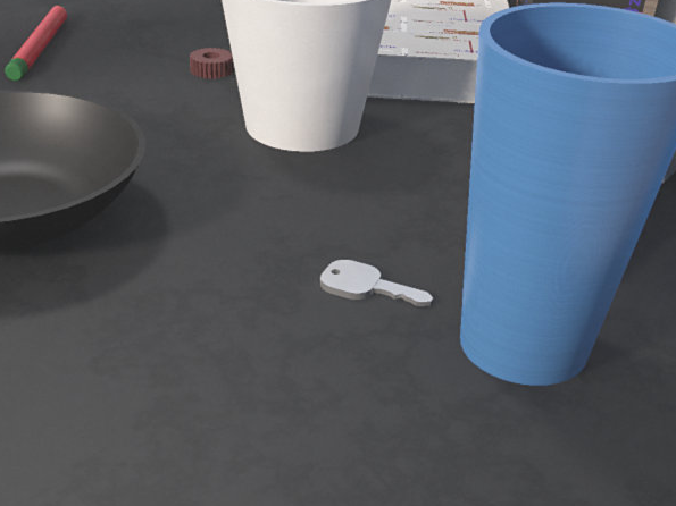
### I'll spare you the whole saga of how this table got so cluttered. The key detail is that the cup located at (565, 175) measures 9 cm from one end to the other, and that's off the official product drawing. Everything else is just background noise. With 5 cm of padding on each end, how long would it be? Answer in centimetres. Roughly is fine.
19

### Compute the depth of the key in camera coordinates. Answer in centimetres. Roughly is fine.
26

